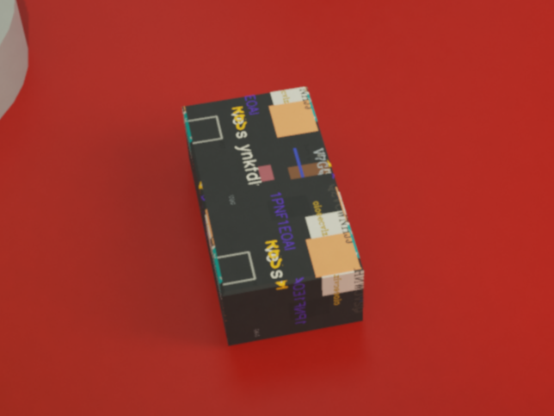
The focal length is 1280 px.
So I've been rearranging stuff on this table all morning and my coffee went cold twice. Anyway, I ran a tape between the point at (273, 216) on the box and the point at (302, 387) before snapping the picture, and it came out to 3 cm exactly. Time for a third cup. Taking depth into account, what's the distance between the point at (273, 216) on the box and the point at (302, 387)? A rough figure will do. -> 3 cm
